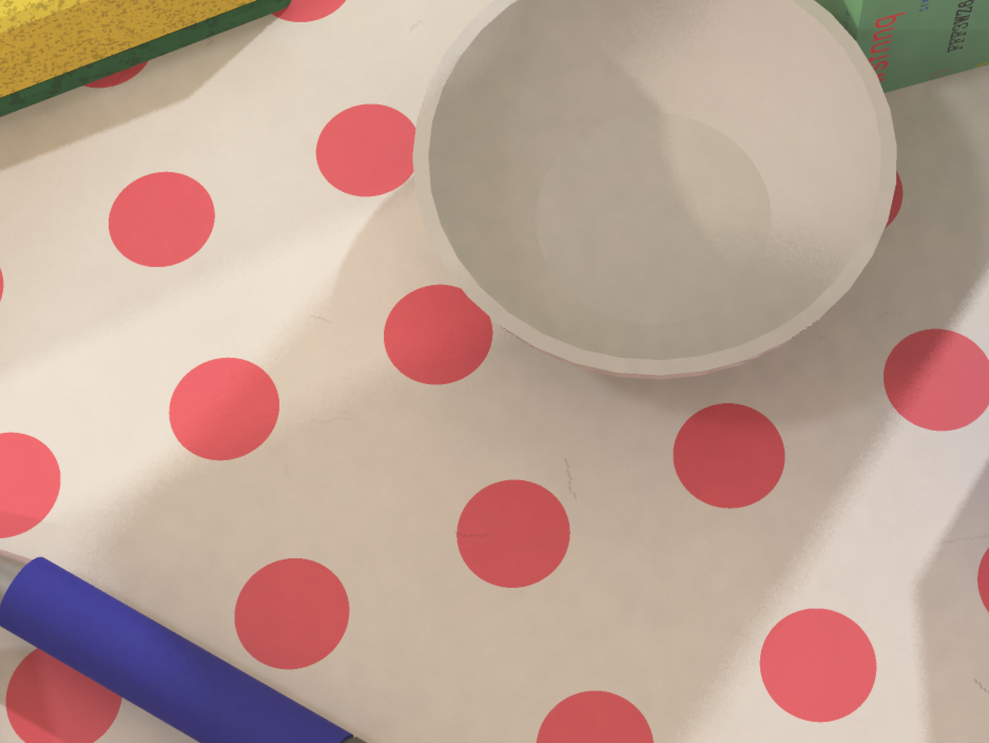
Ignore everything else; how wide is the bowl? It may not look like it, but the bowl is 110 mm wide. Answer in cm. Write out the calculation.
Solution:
Real size ≈ 11.0 cm (your figure)
So the width is 11.0 cm.
